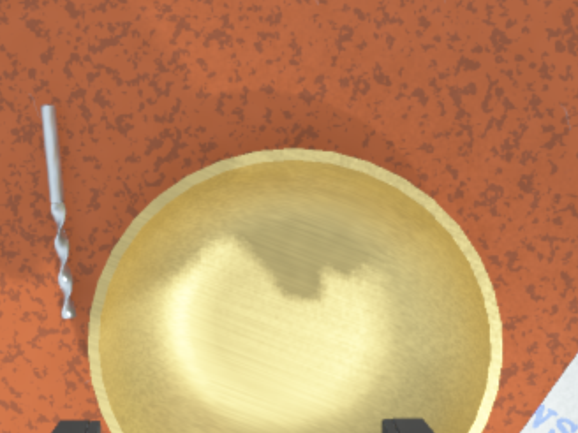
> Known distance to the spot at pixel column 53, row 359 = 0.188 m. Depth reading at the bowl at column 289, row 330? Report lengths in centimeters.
Approx. 18.5 cm.
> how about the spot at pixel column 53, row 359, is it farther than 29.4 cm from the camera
No.
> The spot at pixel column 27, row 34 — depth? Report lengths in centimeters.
Approx. 16.9 cm.
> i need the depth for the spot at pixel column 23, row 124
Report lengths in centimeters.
Approx. 17.4 cm.
